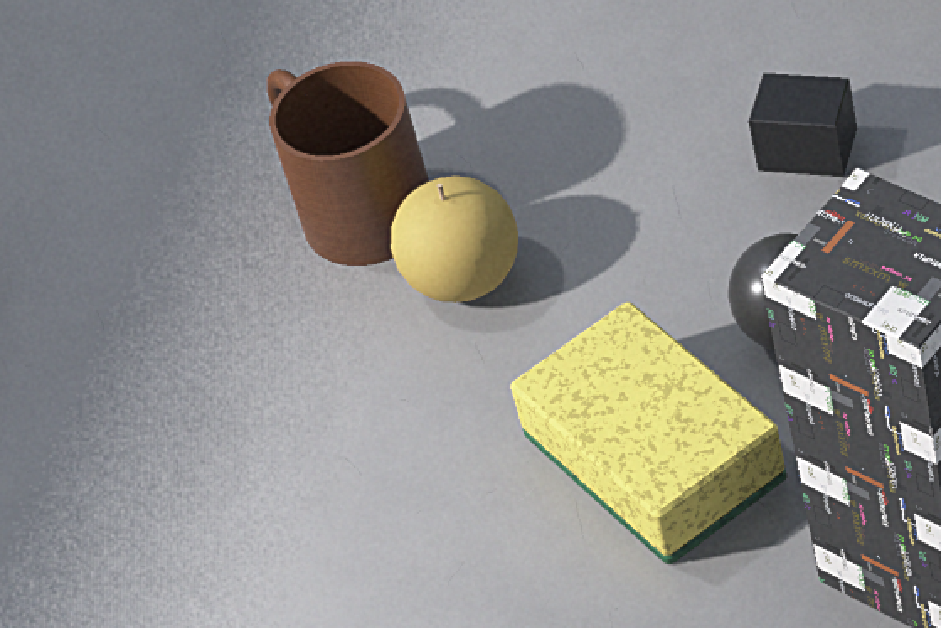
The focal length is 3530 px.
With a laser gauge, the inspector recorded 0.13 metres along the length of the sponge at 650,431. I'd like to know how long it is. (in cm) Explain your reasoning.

Real span ≈ 13.0 cm (given)
Answer: 13.0 cm
